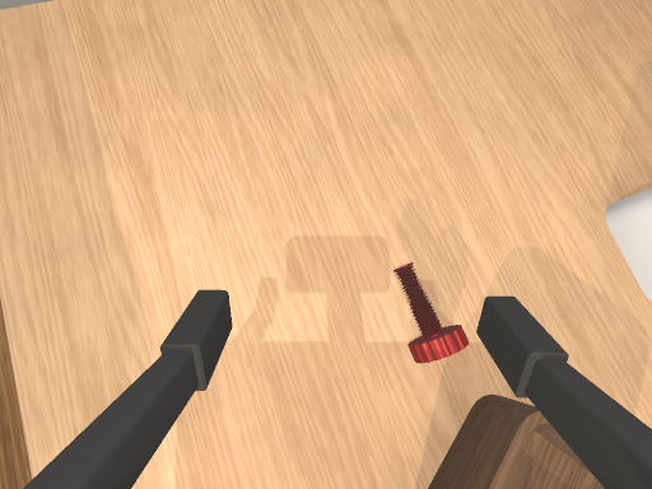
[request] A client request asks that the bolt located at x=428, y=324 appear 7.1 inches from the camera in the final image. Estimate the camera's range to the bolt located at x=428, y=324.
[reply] About 8.8 inches.
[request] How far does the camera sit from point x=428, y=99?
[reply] About 11.8 inches.
